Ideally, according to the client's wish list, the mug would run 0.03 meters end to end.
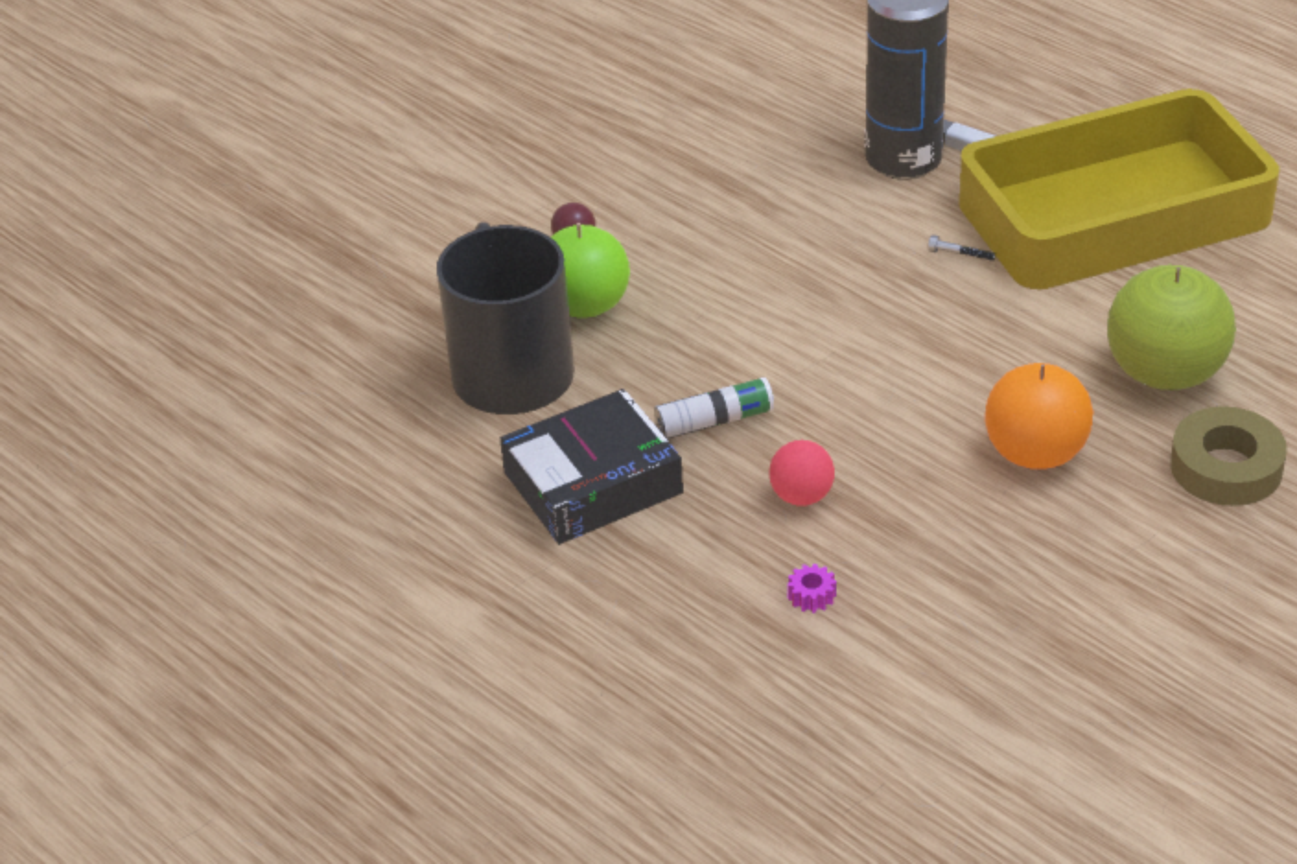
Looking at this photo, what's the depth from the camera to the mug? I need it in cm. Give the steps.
True span ~ 11.5 cm
Edge pixels: (496, 226), (514, 413)
Apparent span = sqrt((514 - 496)**2 + (413 - 226)**2) = 188 px
Focal length ~ 2400 px
Depth = focal length * true span / apparent span = 2400 * 11.5 / 188 = 146.8 cm
